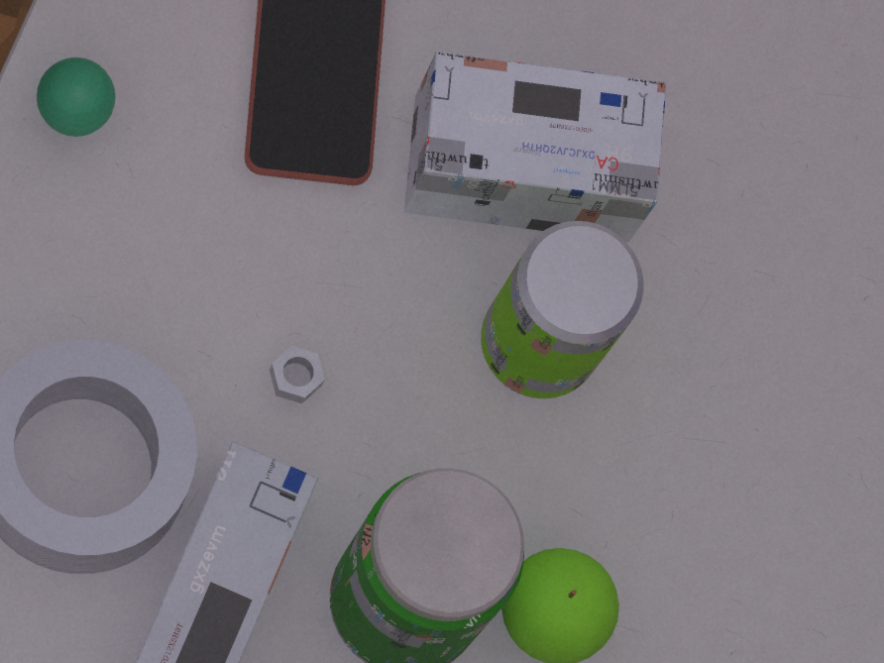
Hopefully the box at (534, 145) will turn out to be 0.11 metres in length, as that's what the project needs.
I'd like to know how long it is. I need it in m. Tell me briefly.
Somewhere around 0.13 metres.
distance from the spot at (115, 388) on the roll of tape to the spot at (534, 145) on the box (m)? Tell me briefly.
0.26 metres
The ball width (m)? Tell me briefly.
Looks like 0.04 metres.
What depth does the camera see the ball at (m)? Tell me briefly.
Somewhere near 2.04 metres.
